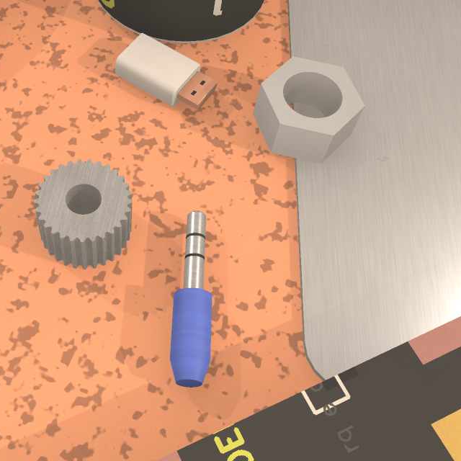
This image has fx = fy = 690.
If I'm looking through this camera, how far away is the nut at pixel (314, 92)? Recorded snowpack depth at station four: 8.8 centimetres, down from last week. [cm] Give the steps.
Physical size ≈ 3.5 cm
Edges: (257, 98), (356, 121)
Size in pixels = √((356 − 257)² + (121 − 98)²) = 102 px
Depth = focal length × physical size / size in pixels = 690 × 3.5 / 102 = 23.7 cm
